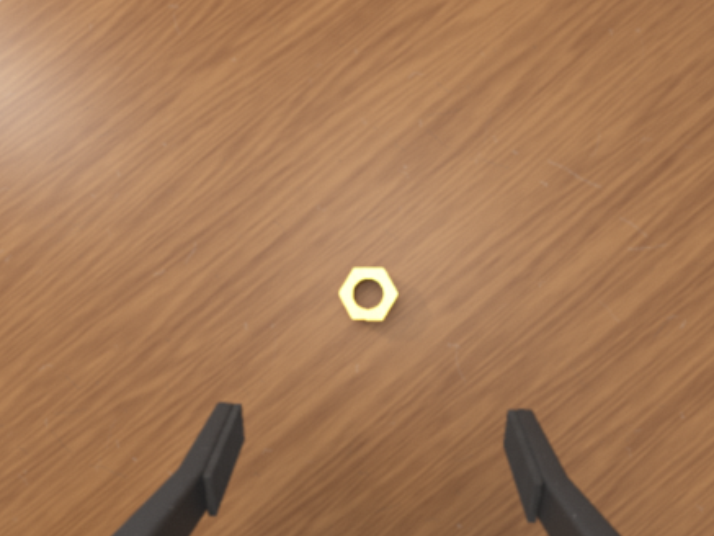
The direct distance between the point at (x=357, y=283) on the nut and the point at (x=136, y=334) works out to 5 inches.
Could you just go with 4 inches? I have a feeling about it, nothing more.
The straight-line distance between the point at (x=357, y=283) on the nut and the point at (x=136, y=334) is 5 inches.
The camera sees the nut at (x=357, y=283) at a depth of 10 inches.
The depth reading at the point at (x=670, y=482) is 10 inches.
